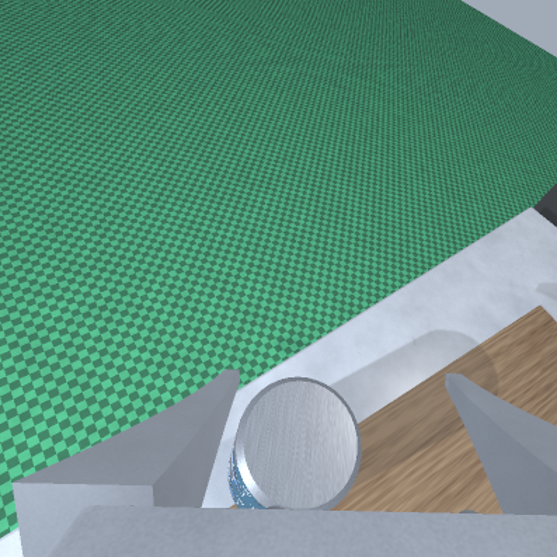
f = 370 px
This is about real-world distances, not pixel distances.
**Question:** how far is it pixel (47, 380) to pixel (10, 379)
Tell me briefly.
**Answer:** Looks like 0.089 metres.

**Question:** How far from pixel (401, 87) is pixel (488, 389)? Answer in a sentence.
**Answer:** That's roughly 2.644 metres.

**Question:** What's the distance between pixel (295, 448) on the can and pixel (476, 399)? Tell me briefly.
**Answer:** approx 0.123 metres

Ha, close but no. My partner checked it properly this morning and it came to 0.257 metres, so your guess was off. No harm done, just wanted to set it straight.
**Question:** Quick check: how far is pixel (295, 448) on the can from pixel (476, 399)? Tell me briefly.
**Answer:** Based on your figure, 0.257 metres.

